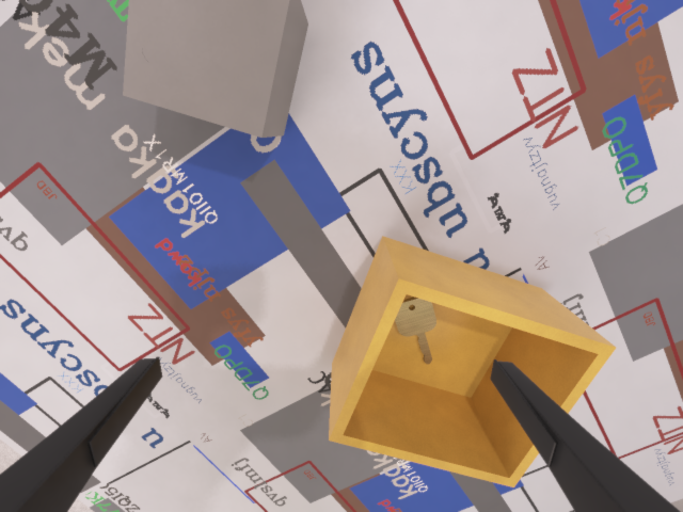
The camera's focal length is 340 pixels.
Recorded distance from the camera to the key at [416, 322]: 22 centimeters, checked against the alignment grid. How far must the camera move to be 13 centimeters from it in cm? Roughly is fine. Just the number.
9

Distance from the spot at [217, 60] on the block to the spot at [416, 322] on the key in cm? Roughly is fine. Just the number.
18

